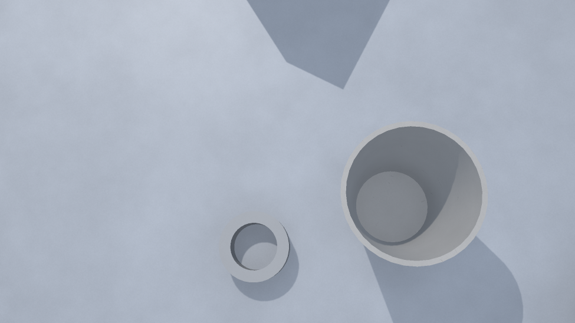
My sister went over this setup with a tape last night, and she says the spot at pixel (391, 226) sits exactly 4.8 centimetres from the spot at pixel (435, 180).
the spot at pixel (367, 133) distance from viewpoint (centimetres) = 40.5
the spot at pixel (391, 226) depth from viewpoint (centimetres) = 39
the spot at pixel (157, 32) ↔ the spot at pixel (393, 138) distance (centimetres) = 20.5
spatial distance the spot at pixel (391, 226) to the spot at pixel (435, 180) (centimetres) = 4.8
